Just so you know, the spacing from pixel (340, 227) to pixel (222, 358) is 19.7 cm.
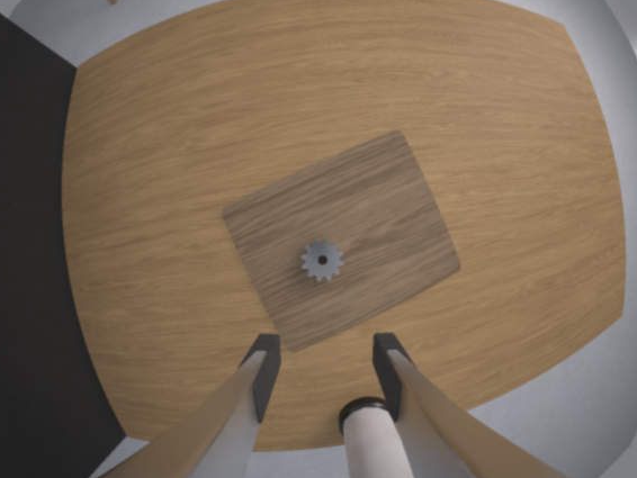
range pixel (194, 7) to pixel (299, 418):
143.4 cm
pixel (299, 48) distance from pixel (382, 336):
31.9 cm
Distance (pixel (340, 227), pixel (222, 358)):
19.7 cm
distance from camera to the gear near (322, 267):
25.5 cm
